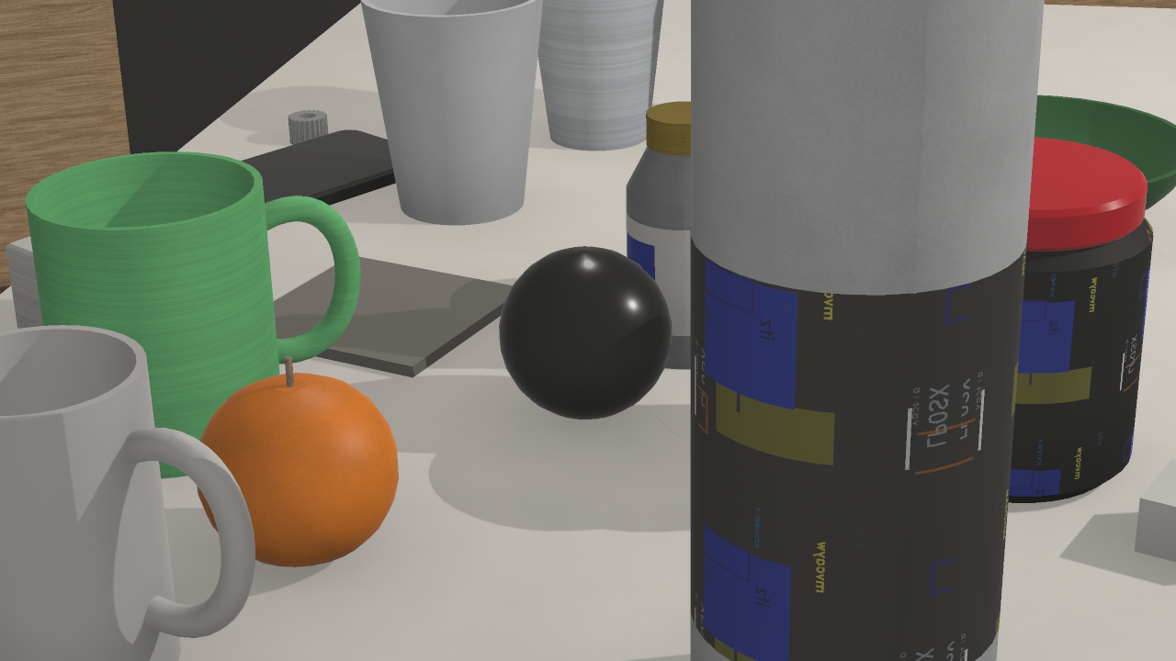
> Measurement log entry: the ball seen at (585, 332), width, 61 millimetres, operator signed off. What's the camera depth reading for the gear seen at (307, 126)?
That's 1027 millimetres.
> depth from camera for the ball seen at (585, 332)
698 millimetres from the camera.
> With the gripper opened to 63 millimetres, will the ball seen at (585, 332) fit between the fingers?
Yes.
